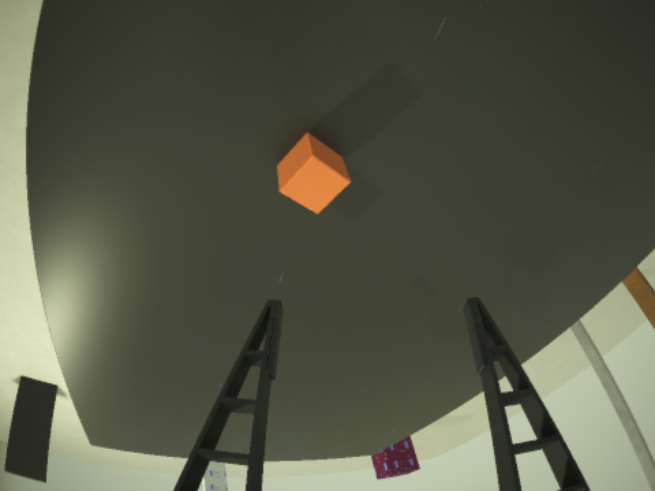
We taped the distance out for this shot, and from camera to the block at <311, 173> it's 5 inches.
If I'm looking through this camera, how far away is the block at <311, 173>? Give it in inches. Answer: 5 inches
